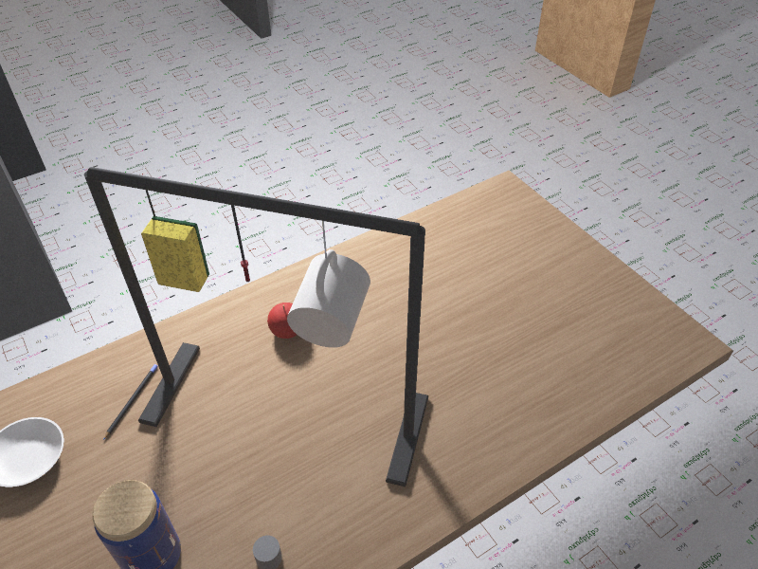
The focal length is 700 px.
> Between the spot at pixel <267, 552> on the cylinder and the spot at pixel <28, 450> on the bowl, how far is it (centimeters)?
42.1 cm
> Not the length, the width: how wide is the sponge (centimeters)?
6.7 cm
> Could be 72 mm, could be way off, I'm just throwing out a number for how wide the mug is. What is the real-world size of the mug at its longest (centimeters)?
11.8 cm
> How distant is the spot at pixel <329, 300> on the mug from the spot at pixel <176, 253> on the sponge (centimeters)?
19.4 cm
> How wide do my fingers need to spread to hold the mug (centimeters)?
7.8 cm
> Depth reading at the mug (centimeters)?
84.7 cm
